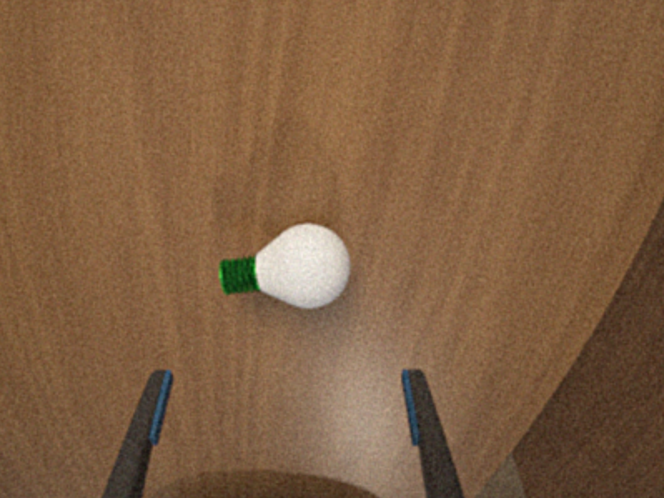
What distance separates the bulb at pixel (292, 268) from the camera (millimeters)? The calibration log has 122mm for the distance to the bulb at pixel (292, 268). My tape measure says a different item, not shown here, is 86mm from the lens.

The answer is 122mm.

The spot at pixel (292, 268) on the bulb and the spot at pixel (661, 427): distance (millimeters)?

I get 472mm.

